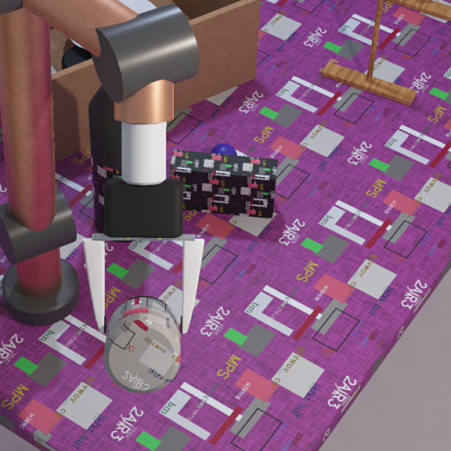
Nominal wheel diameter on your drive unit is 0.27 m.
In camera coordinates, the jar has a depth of 1.37 m.
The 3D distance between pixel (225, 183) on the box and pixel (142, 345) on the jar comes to 0.58 m.
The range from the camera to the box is 1.92 m.
